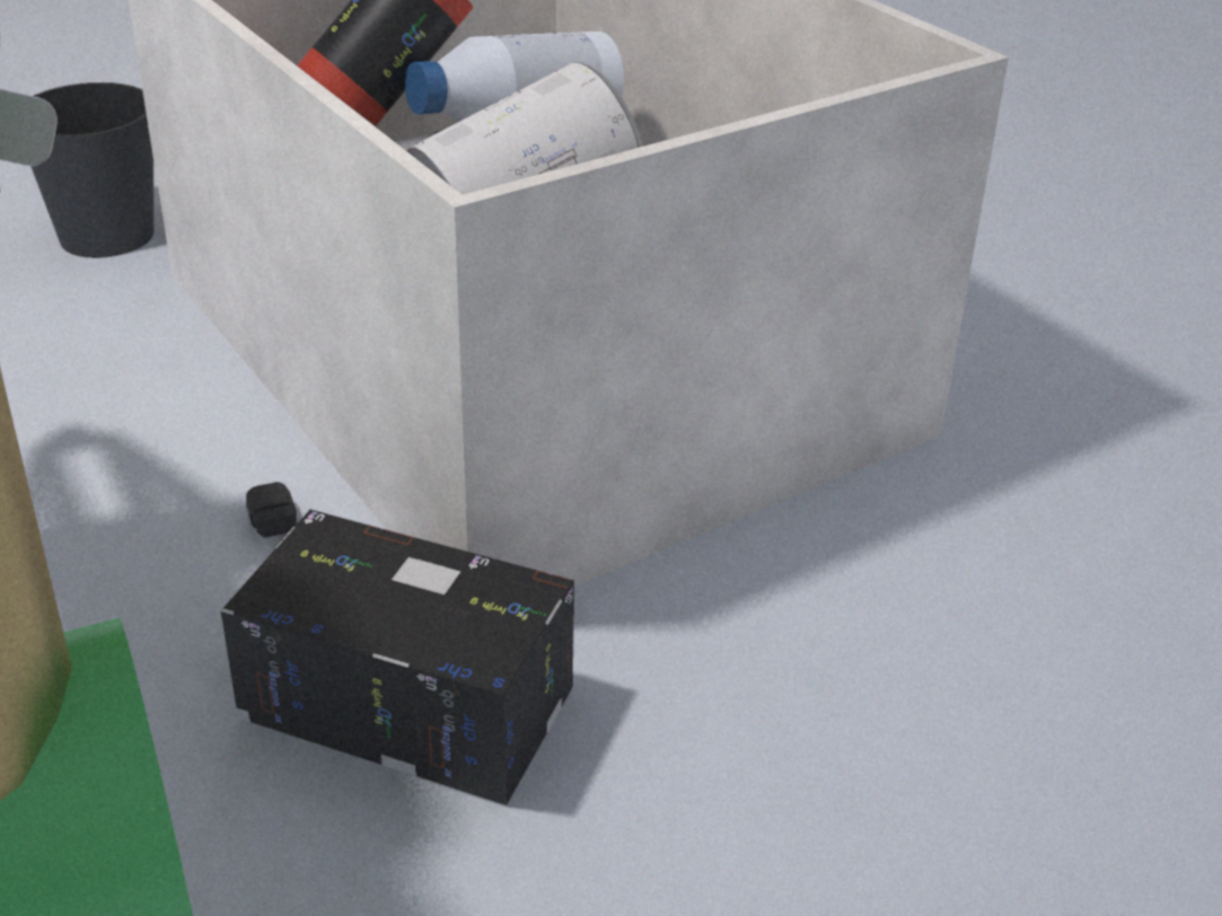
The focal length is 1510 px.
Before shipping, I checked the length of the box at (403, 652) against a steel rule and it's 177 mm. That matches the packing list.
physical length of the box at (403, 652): 177 mm
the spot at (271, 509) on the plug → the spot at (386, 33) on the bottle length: 349 mm
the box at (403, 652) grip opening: 114 mm
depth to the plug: 909 mm
